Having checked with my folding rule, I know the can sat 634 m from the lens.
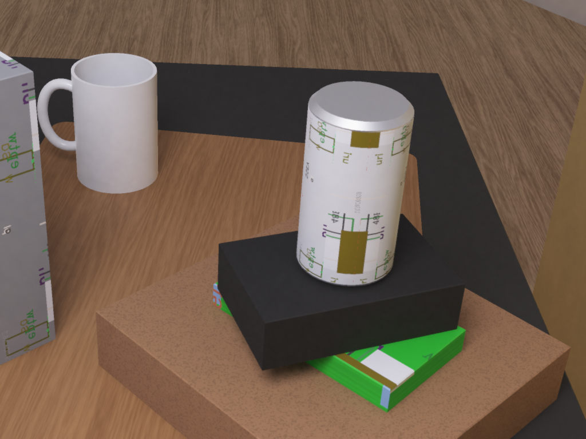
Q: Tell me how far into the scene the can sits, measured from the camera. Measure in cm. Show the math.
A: 634 m can't be right, so I'll go by the picture.
Actual size ≈ 13.3 cm
Edge pixels: (346, 287), (363, 82)
Apparent size = √((363 - 346)² + (287 - 82)²) = 206 px
Focal length ≈ 980 px
Distance = focal length · actual size / apparent size = 980 · 13.3 / 206 = 63.3 cm
